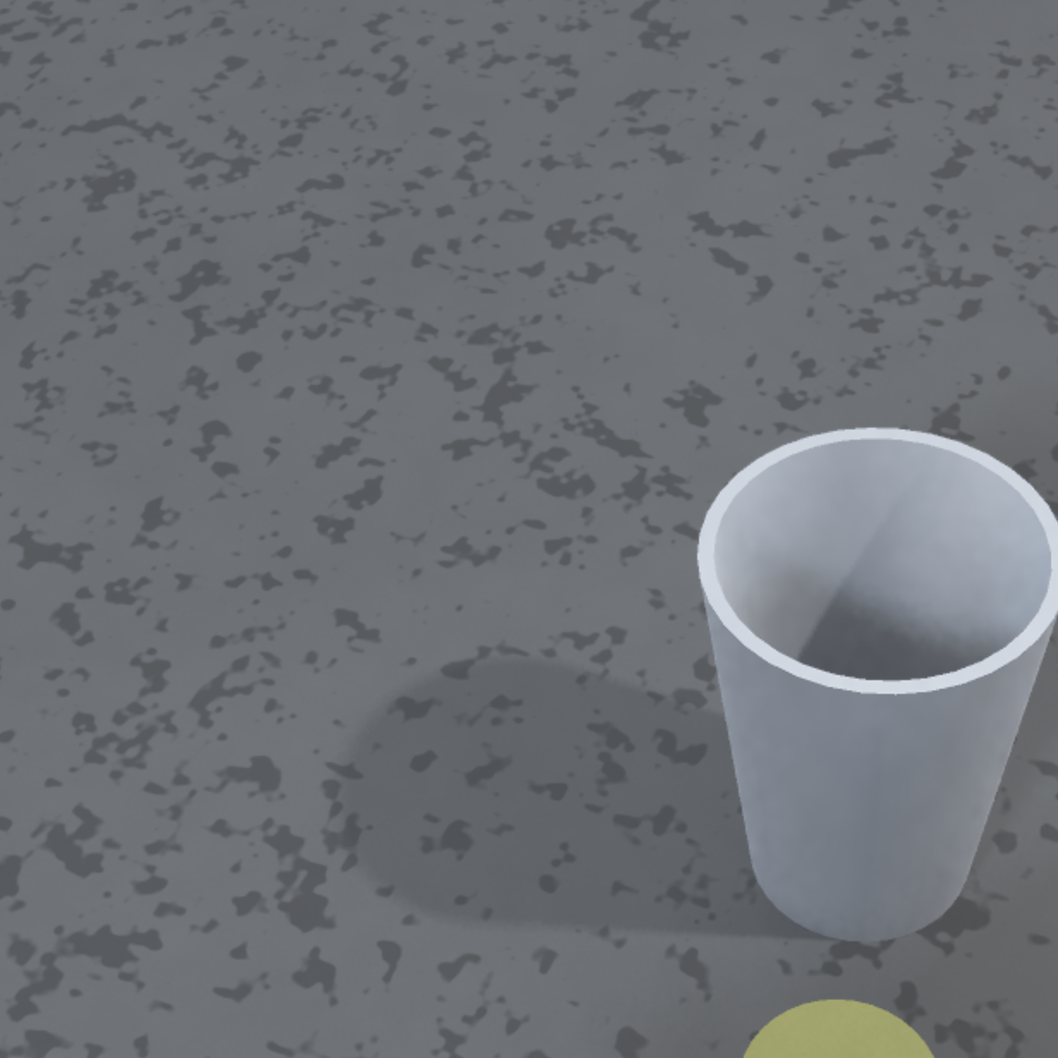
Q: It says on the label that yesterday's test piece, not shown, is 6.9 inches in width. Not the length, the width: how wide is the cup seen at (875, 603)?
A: ~2.4 inches
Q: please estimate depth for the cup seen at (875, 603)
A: ~17 inches
